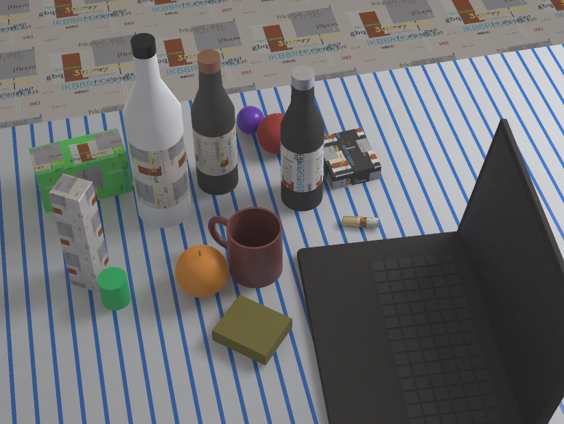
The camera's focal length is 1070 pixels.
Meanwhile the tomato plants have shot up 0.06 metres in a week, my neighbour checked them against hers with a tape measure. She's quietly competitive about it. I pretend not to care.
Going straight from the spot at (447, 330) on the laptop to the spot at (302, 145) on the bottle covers 0.31 metres.
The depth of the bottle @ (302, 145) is 1.43 metres.
